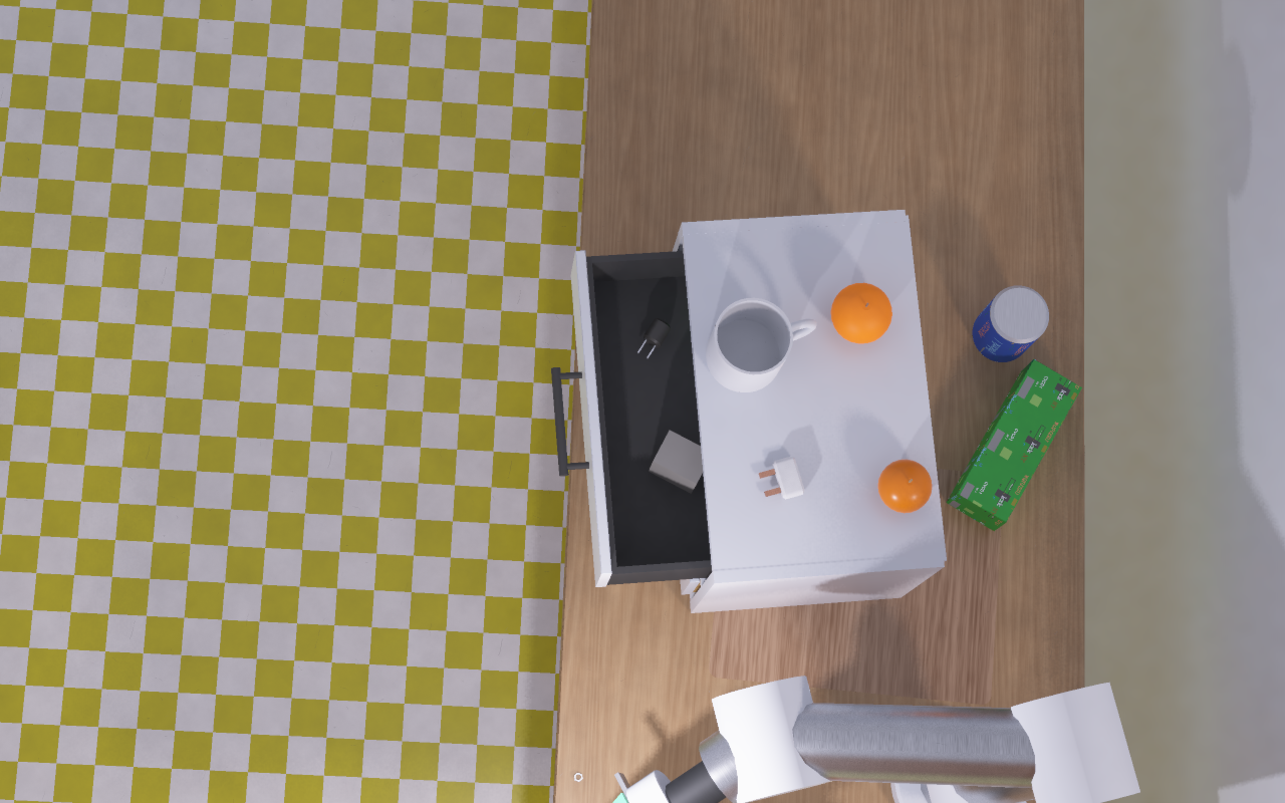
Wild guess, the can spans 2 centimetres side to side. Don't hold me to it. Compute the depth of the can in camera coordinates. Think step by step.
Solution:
Actual span ≈ 7.1 cm
Edge pixels: (989, 303), (1030, 344)
Span in pixels = √((1030 − 989)² + (344 − 303)²) = 58 px
Focal length ≈ 2340 px
Distance = focal length × actual span / span in pixels = 2340 × 7.1 / 58 = 286.4 cm
